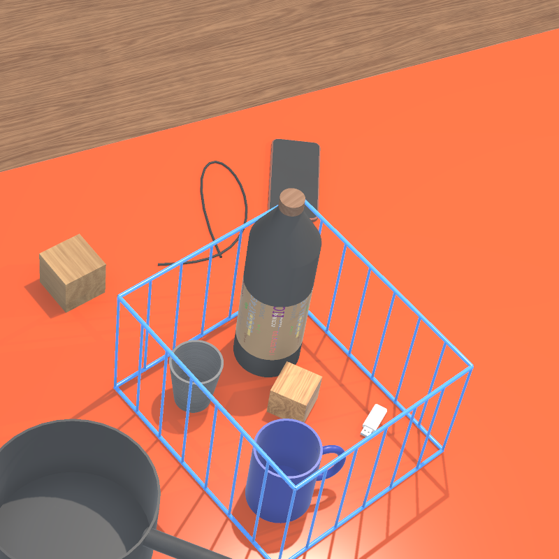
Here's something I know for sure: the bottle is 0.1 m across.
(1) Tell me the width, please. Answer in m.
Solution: 0.1 m.
